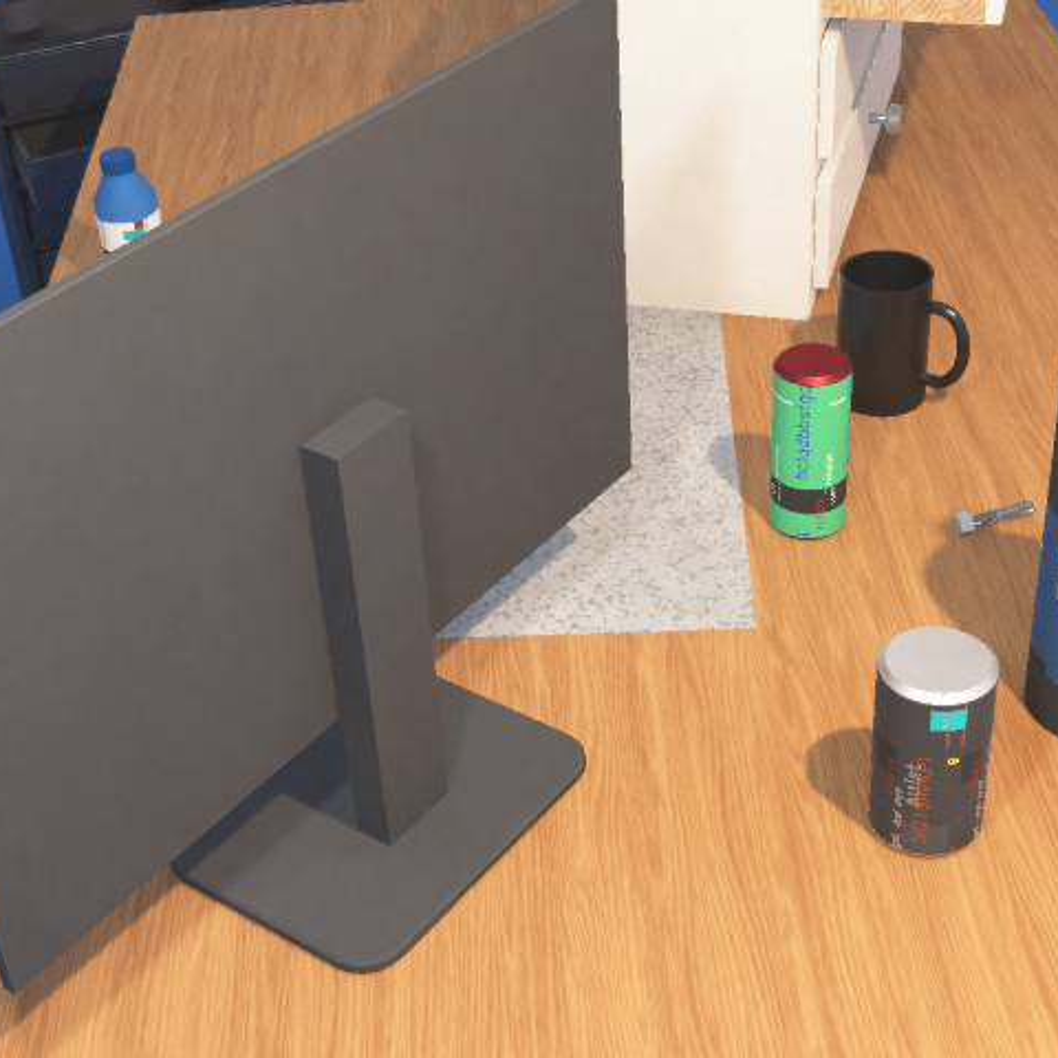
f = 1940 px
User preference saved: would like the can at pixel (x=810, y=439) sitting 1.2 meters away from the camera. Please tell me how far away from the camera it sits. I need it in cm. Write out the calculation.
Physical size ≈ 13.8 cm
Opposite edges: (804, 539), (814, 345)
Apparent size = sqrt((814 - 804)^2 + (539 - 345)^2) = 194 px
Depth = focal length * physical size / apparent size = 1940 * 13.8 / 194 = 138.0 cm
